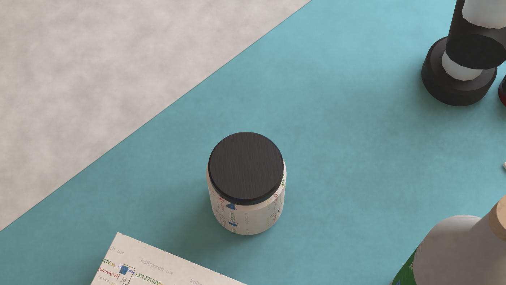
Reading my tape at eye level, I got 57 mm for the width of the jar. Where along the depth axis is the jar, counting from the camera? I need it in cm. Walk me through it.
Actual span = 5.7 cm (from the question)
Endpoints: (208, 190), (286, 175)
Span in the image = sqrt((286 - 208)**2 + (190 - 175)**2) = 79 px
Focal length ~ 680 px
Depth = focal length * actual span / span in the image = 680 * 5.7 / 79 = 49.1 cm
